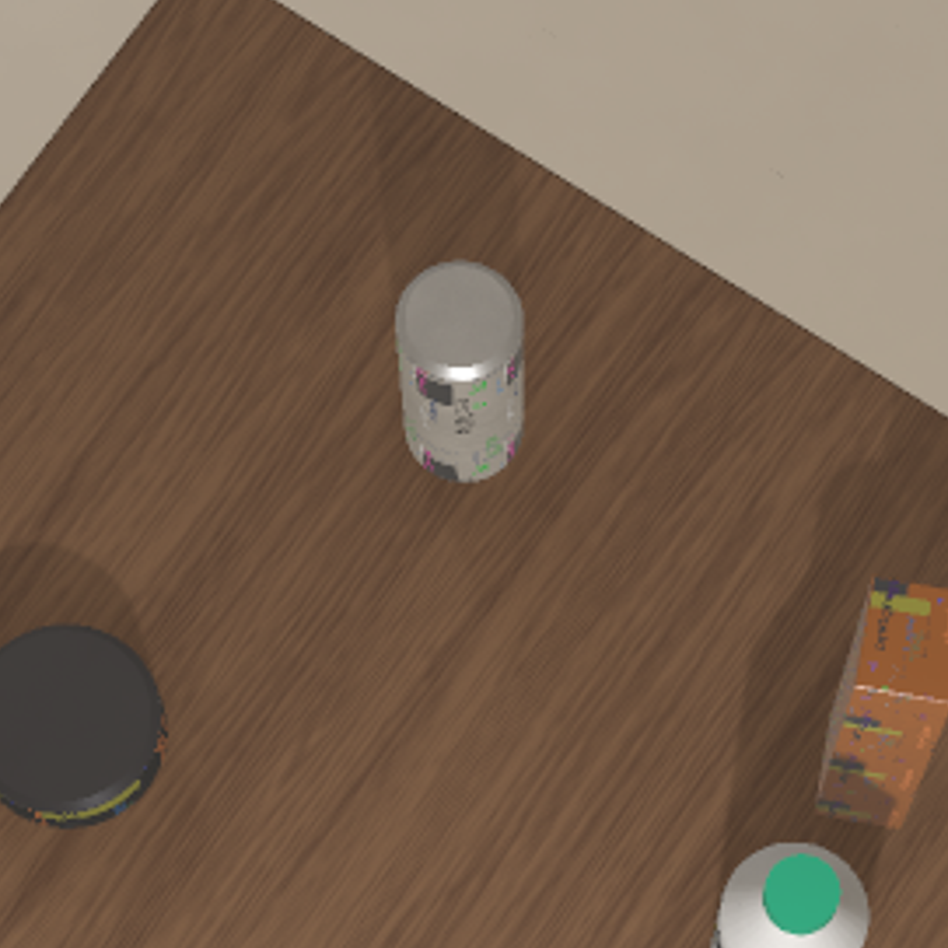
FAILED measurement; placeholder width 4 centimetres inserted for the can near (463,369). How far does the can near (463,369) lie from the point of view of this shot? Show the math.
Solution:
Actual span: about 5.1 cm
Opposite edges: (400, 372), (522, 372)
Span in the image = 522 - 400 = 122 px
Focal length: about 3590 px
Distance = focal length * actual span / span in the image = 3590 * 5.1 / 122 = 150.1 cm
